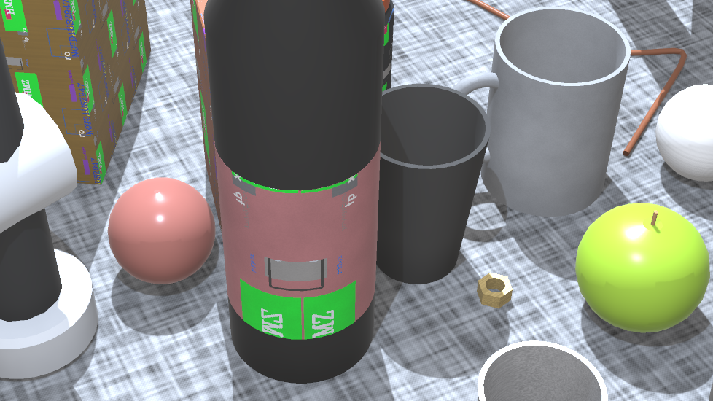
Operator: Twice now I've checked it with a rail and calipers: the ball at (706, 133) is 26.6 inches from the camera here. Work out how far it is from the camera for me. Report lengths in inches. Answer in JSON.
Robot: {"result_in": 26.6}
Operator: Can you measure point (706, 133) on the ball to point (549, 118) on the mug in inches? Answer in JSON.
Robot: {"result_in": 3.9}
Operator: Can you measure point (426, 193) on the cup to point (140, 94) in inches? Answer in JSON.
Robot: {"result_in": 9.9}
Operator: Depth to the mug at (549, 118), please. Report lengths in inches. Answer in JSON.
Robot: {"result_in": 25.3}
